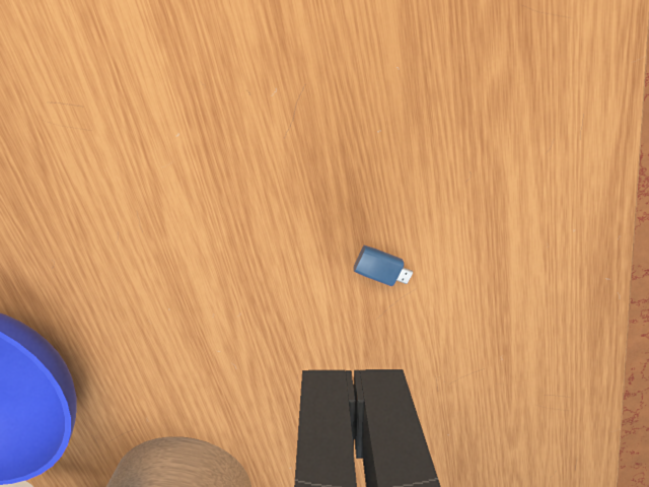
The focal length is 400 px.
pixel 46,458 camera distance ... 22cm
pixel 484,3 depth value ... 17cm
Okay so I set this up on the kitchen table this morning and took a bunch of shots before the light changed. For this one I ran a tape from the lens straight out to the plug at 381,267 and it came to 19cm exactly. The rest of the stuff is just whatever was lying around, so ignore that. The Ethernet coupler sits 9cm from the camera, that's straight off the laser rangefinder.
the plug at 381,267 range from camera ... 19cm
